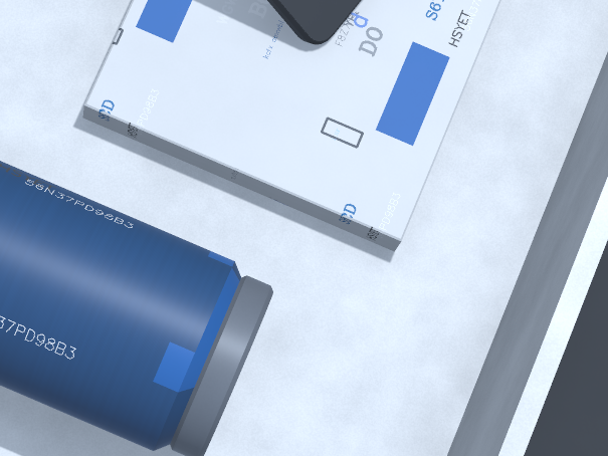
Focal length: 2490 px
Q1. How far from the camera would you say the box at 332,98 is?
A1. approx. 109.5 cm

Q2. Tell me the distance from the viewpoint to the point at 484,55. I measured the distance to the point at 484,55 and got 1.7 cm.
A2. Roughly 113.1 cm. The 1.7 cm figure must have the wrong number or unit.

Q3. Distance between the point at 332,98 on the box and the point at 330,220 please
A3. approx. 5.4 cm

